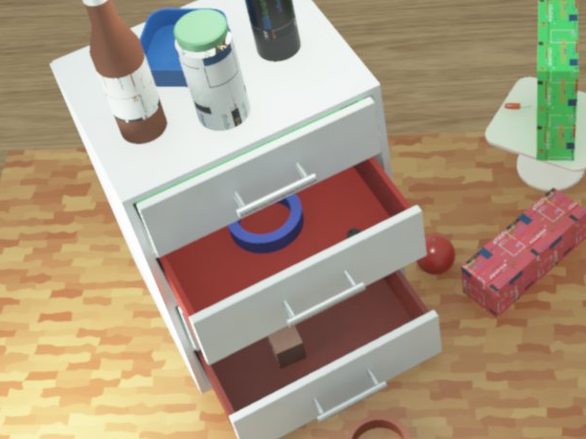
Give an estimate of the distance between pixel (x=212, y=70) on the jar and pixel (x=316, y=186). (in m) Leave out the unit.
0.3
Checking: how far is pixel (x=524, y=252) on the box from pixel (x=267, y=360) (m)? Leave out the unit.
0.4
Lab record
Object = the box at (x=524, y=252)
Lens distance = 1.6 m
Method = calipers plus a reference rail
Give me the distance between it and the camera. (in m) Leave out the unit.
1.6
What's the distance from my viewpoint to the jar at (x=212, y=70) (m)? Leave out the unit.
1.3
